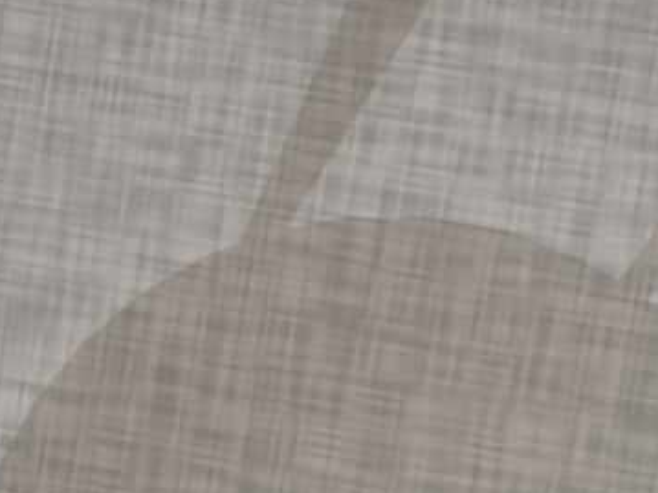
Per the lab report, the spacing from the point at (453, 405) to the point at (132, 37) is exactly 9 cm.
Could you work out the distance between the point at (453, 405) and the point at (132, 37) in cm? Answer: 9 centimetres
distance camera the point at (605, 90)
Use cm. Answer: approximately 14.1 centimetres
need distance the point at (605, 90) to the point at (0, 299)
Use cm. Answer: approximately 11.7 centimetres
